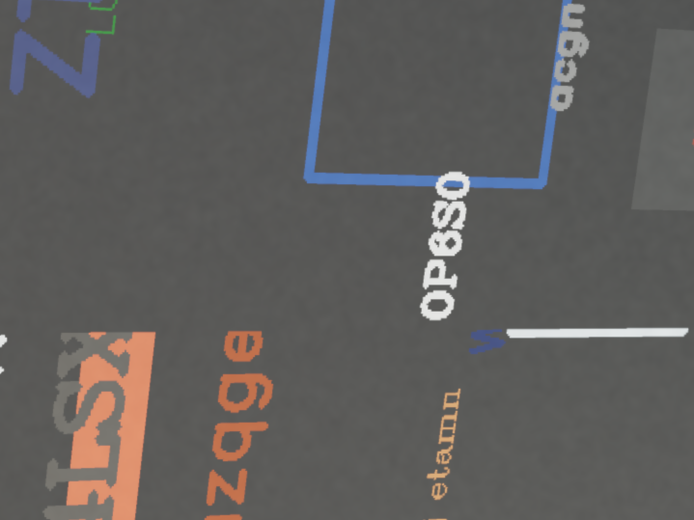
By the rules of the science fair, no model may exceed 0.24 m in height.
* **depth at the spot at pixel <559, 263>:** 0.4 m.
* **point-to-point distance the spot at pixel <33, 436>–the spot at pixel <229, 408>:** 0.03 m.
